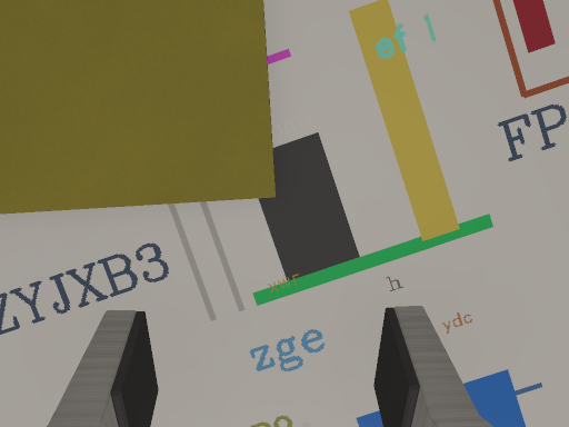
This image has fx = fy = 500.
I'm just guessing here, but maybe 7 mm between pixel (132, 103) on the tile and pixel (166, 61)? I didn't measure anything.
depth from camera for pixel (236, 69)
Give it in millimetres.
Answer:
115 mm
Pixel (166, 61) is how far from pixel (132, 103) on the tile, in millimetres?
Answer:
12 mm
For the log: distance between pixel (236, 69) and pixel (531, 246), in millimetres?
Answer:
82 mm
